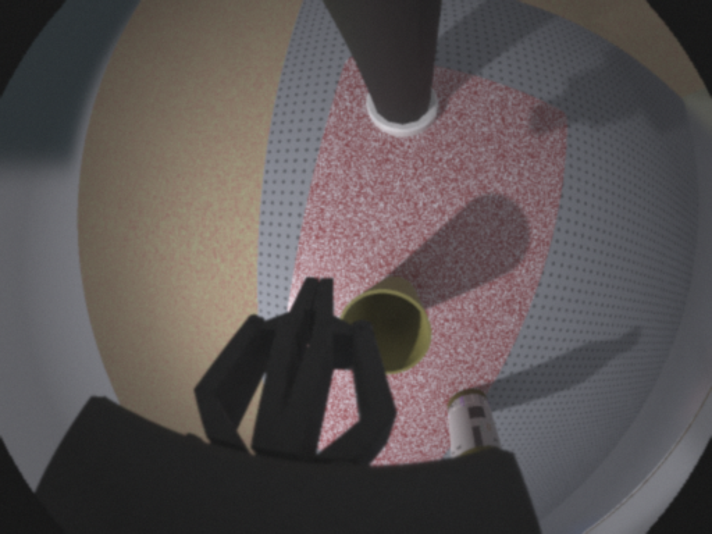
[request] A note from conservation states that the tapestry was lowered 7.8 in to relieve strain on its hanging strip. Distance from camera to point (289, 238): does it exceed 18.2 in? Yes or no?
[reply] No
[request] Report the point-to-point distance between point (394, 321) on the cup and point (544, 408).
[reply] Straight line: 13 in.
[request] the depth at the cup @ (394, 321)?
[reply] About 12.1 in.
